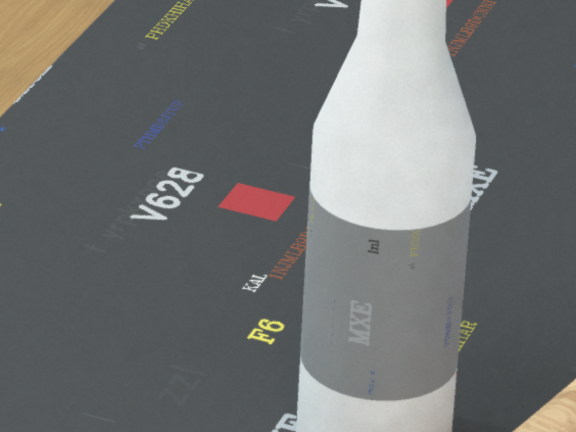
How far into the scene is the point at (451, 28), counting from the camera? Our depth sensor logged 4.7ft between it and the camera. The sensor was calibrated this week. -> 4.7ft
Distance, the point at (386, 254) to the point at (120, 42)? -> 1.1ft
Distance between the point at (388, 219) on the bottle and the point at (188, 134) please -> 0.8ft
